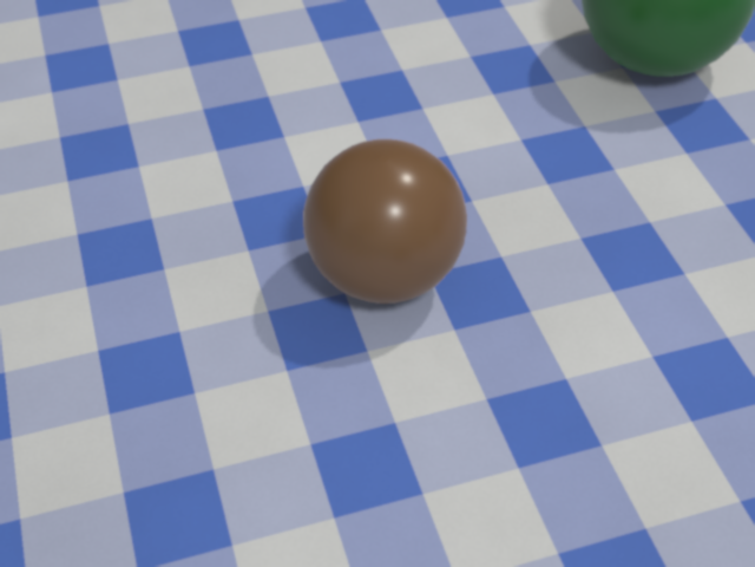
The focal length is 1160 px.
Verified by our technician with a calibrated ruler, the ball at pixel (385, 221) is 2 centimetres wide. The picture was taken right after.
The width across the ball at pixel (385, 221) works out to 2 centimetres.
